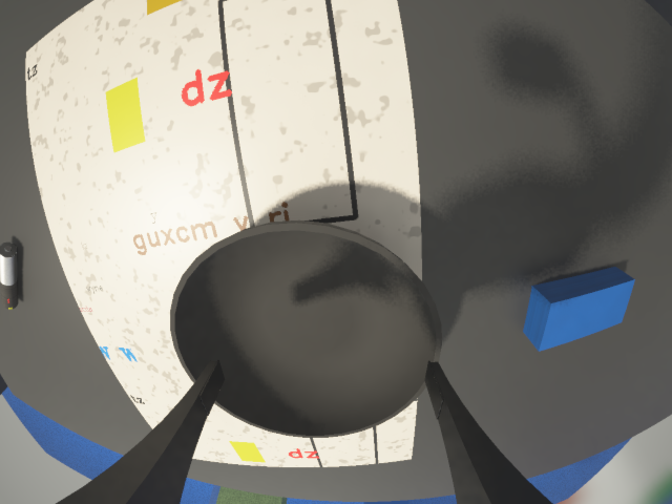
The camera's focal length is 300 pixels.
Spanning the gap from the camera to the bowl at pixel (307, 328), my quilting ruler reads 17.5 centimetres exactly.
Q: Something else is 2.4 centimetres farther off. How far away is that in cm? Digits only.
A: 19.9
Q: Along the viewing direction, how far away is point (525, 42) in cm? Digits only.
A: 11.5
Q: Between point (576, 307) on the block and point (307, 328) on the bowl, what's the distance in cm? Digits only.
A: 17.4
